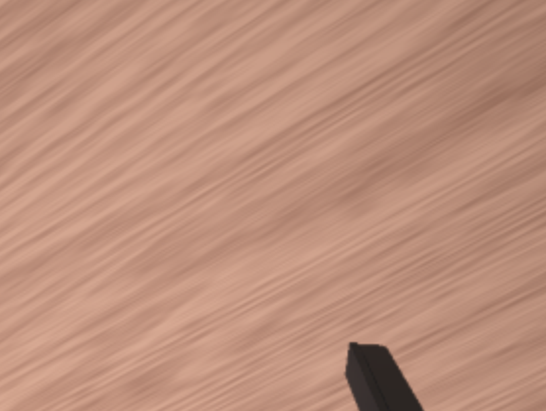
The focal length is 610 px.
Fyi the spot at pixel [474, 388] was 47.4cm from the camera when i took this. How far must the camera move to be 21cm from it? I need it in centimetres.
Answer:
It works out to 26.4cm.
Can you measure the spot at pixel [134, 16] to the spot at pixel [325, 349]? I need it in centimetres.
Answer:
25.7cm
